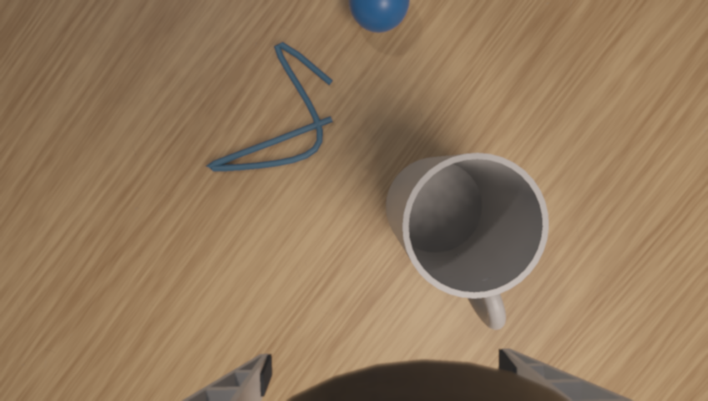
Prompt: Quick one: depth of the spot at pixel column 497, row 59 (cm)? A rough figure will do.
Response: ~34 centimetres

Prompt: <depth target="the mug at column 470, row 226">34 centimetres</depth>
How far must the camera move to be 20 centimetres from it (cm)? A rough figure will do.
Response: 14 centimetres

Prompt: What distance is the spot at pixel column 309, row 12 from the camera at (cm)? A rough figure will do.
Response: ~33 centimetres

